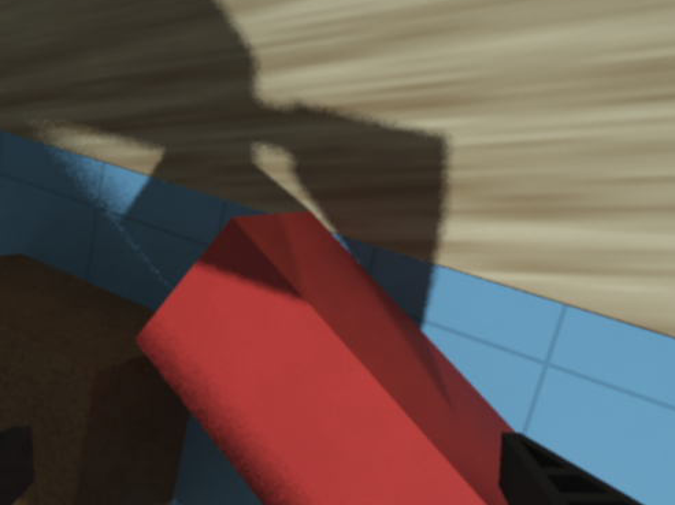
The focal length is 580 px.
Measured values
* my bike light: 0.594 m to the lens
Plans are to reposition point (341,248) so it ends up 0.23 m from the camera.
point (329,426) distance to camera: 0.144 m
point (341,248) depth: 0.184 m
